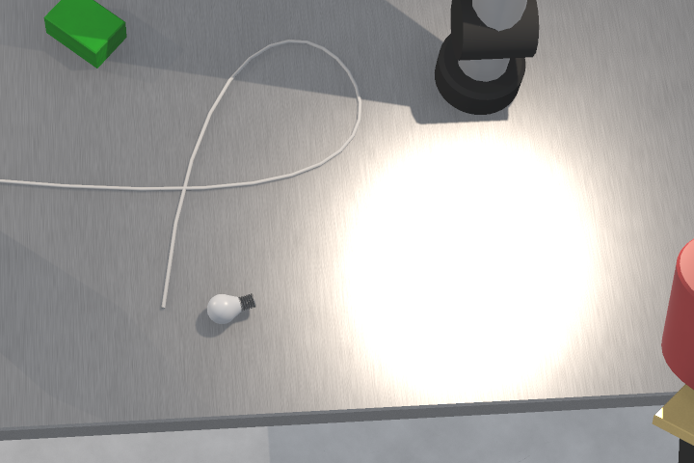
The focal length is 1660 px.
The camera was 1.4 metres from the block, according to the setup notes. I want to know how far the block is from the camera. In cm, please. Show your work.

Depth ≈ 140.0 cm (as stated)
No estimate is needed, so the answer is 140.0 cm.
